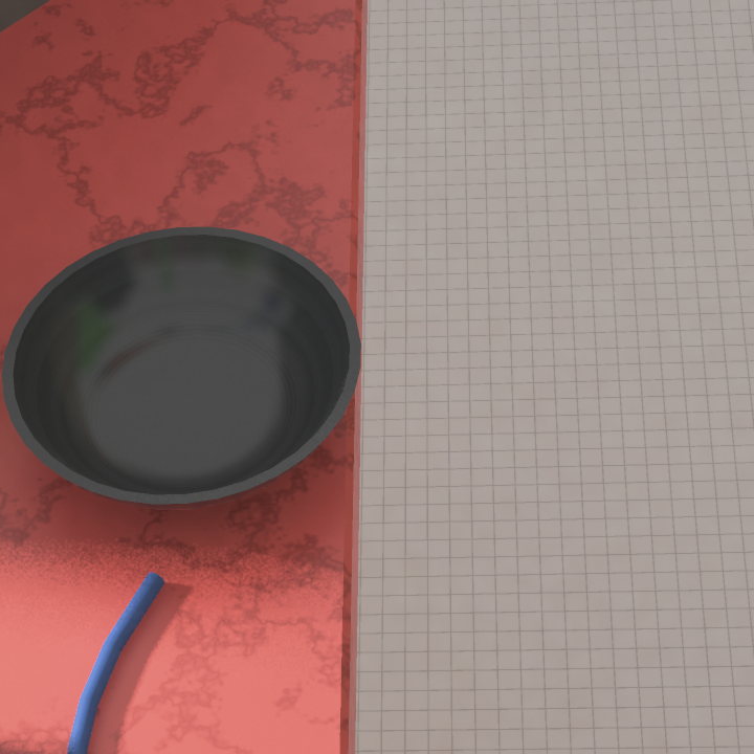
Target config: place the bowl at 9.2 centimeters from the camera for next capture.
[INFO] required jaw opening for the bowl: 9.4 centimeters.
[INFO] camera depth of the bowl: 72.1 centimeters.
